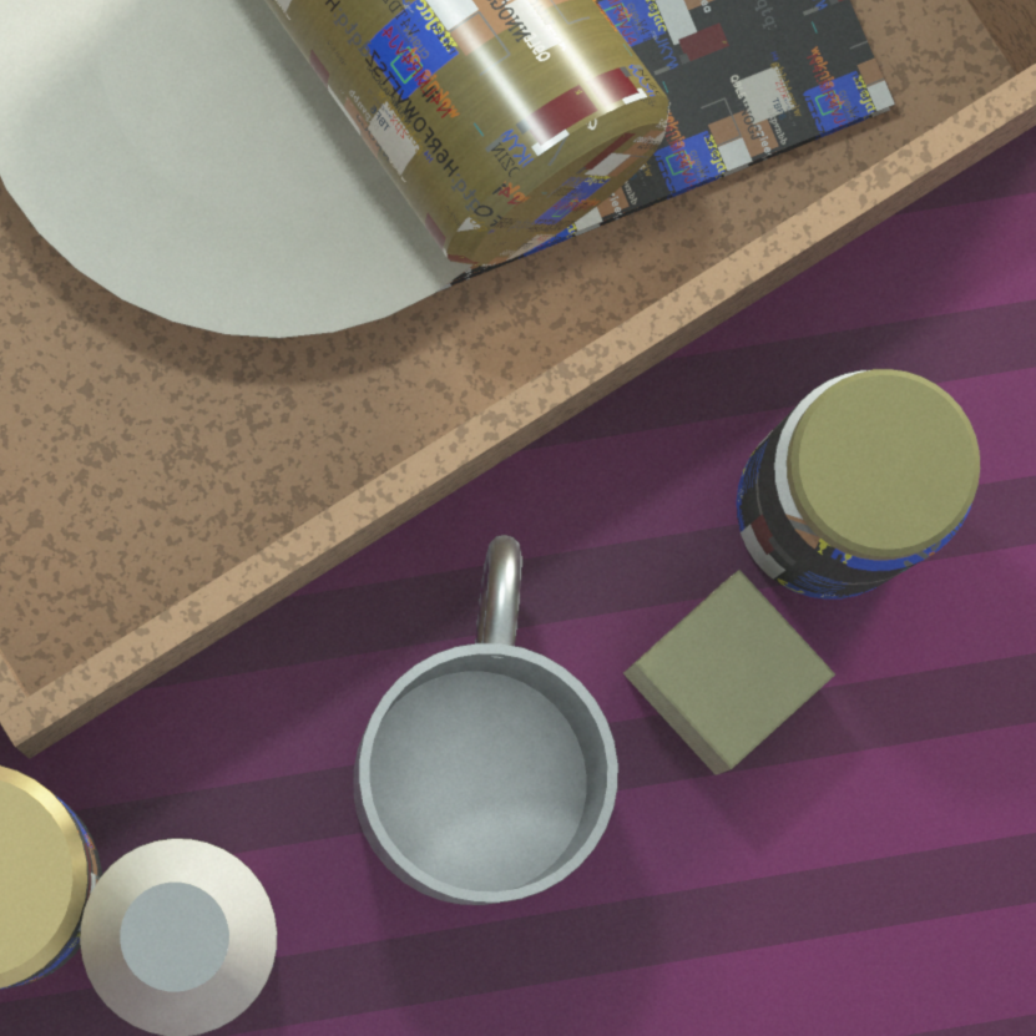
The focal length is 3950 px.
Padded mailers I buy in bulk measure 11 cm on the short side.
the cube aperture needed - 5 cm
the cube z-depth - 122 cm
